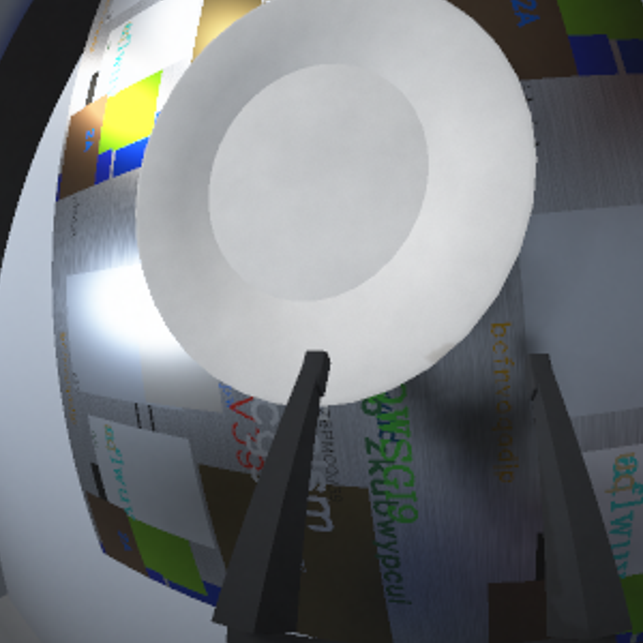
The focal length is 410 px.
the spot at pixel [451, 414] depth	170 millimetres
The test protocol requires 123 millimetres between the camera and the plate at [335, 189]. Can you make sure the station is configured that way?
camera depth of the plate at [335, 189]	181 millimetres
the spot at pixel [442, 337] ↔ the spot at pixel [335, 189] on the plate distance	84 millimetres
